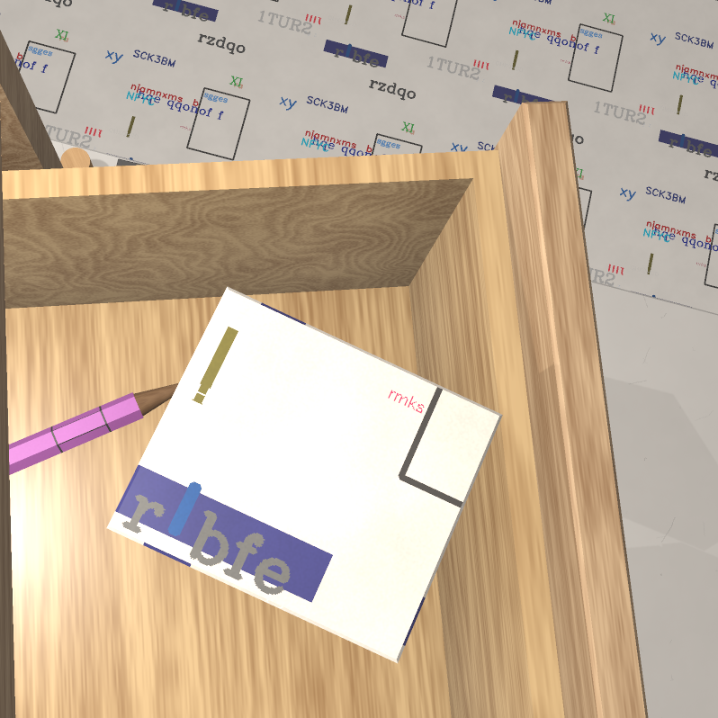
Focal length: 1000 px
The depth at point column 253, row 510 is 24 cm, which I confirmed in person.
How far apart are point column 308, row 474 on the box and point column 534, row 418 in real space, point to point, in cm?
6.3 cm
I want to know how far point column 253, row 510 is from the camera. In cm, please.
24 cm
